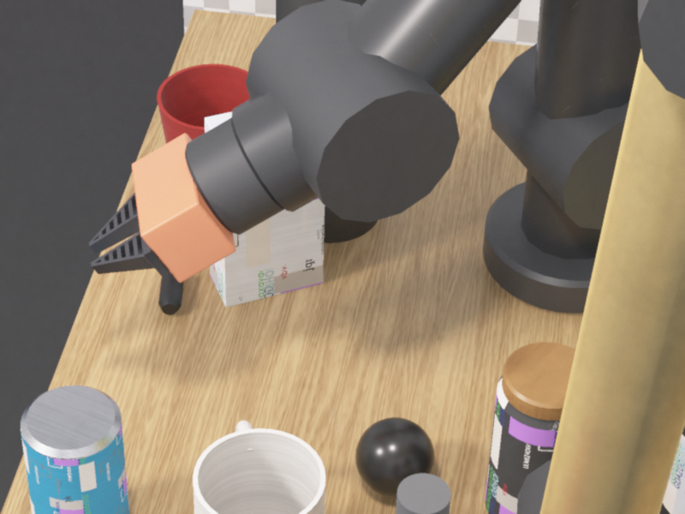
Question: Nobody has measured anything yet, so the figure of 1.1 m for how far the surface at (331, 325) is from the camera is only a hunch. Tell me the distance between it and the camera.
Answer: 1.48 m, roughly.

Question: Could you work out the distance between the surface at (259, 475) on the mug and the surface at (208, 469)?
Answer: Estimated: 0.05 m.

